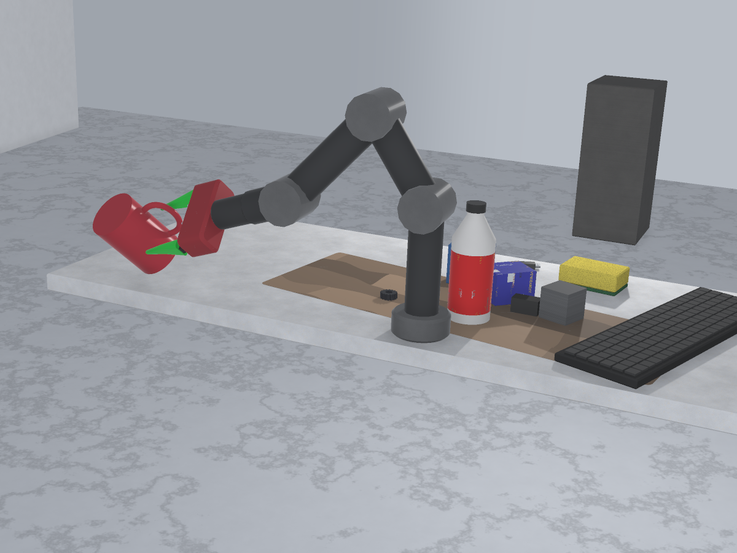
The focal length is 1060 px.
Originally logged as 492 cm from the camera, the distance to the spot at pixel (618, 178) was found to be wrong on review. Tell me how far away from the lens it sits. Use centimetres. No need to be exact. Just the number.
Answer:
466
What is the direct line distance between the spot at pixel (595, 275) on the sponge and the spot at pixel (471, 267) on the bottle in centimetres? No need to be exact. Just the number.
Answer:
29
